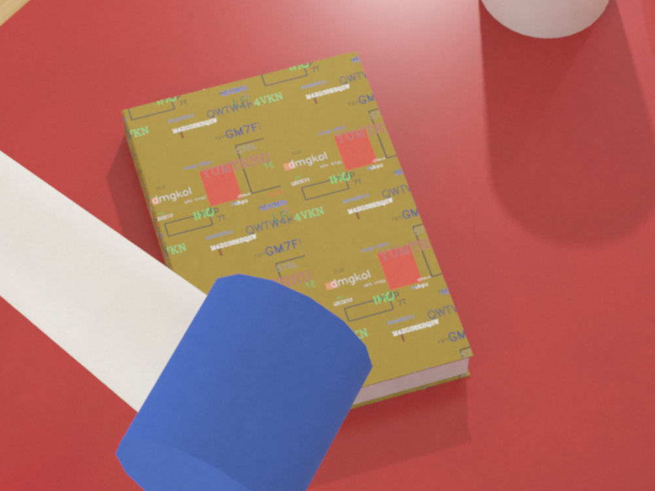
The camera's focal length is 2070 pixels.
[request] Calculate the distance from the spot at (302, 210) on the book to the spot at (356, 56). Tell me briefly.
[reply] Around 11.1 cm.
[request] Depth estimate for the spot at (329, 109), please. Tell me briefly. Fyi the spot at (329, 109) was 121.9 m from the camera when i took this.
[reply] 121.9 m can't be right. It looks like about 121.9 cm.
